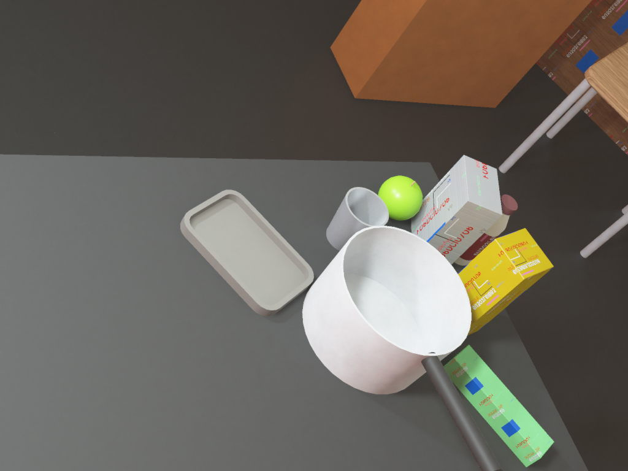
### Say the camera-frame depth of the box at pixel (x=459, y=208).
1.318 m

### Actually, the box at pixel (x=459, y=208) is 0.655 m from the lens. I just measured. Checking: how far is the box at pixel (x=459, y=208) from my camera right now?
0.655 m

